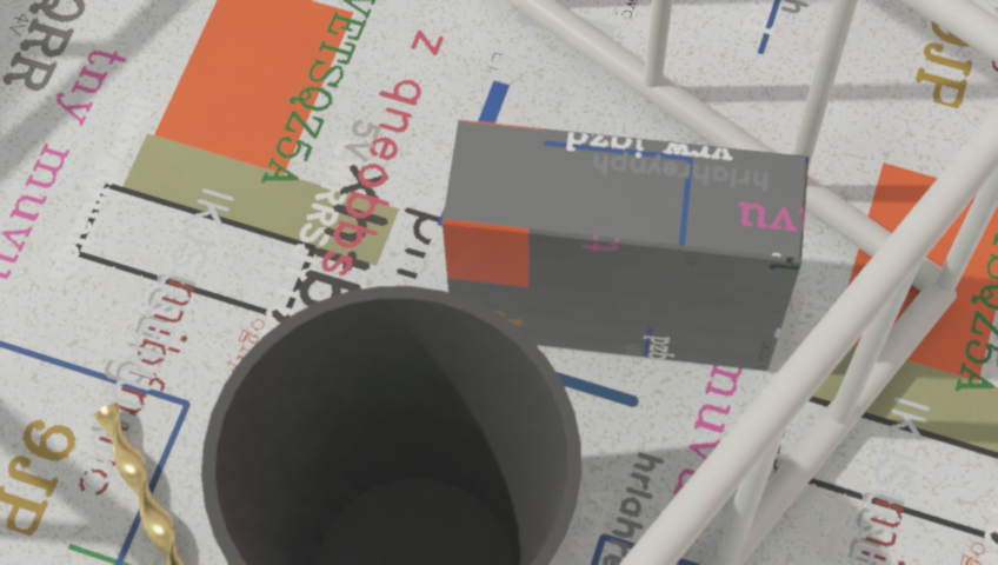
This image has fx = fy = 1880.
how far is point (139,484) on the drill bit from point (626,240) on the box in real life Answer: 5.7 in
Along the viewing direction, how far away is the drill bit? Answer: 19.1 in
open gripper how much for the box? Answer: 3.3 in
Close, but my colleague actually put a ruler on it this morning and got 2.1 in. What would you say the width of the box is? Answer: 2.1 in
